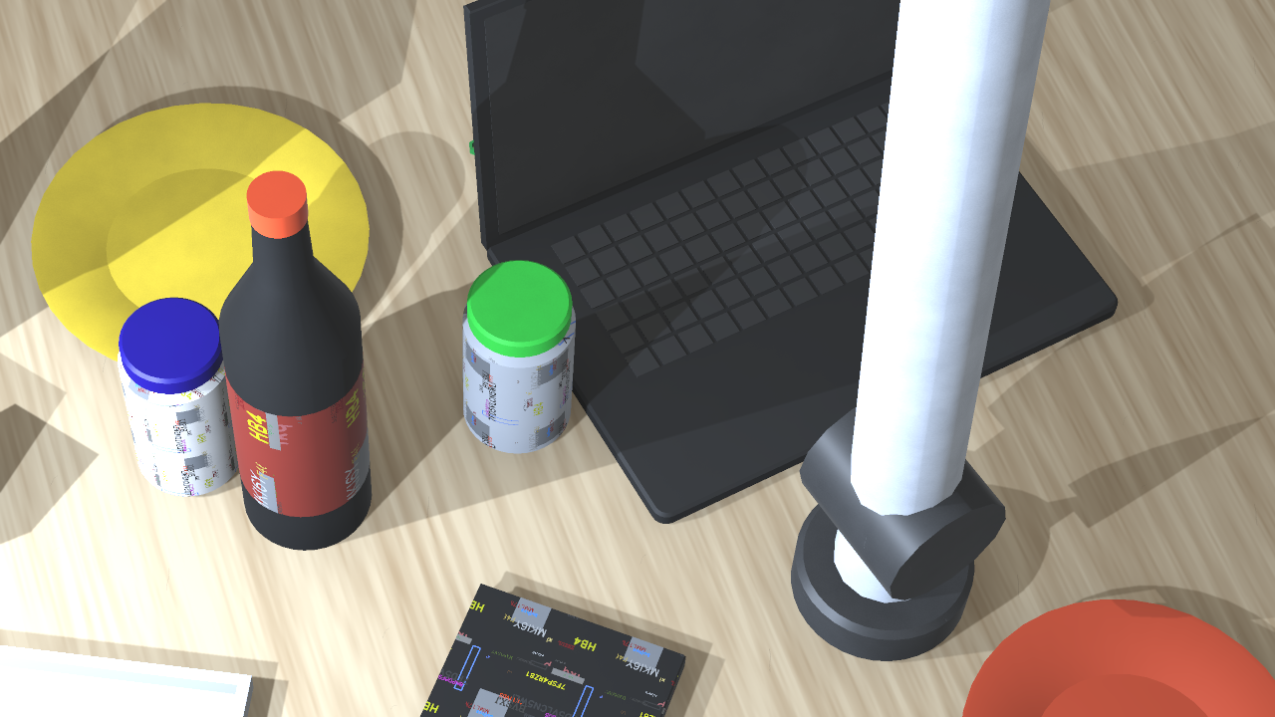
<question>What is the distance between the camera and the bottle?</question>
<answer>About 1.43 metres</answer>
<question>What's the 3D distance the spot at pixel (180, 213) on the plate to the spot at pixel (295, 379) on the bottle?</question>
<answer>About 0.32 metres</answer>
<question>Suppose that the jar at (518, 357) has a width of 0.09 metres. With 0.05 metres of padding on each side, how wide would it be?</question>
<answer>0.19 metres</answer>
